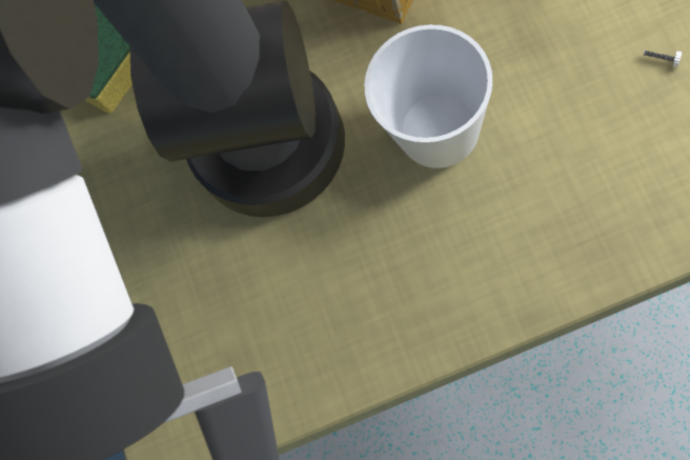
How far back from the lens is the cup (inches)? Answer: 27.4 inches
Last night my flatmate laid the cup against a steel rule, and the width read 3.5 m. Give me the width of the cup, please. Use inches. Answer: Roughly 3.5 inches. The 3.5 m figure must have the wrong number or unit.
